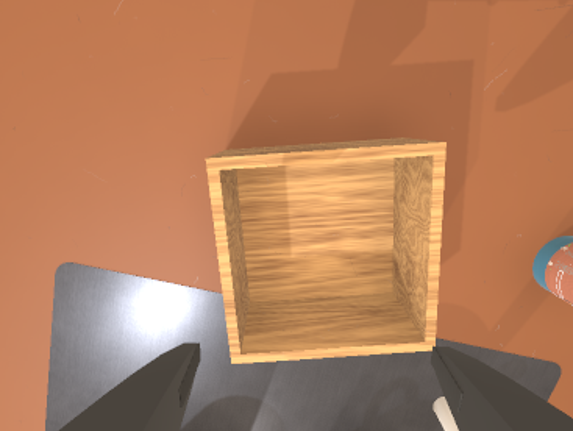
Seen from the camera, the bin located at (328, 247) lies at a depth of 29.3 cm.
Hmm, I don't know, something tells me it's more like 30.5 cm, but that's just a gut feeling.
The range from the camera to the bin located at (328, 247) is 29.3 cm.
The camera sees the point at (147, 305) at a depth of 30.5 cm.
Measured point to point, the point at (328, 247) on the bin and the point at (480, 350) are 16.2 cm apart.
